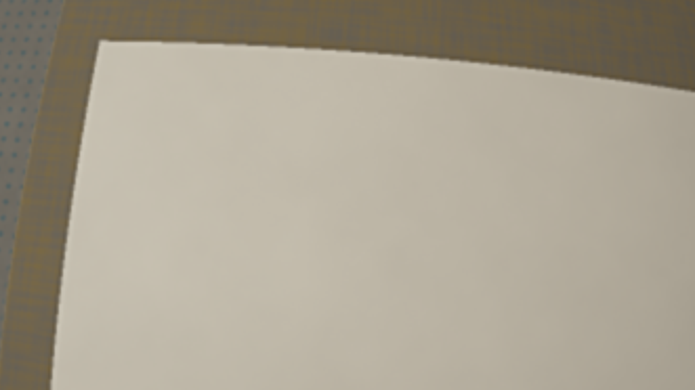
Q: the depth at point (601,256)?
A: 295 mm.
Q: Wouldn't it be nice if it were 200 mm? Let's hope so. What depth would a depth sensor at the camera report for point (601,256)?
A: Around 295 mm.
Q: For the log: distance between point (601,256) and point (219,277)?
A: 181 mm or so.
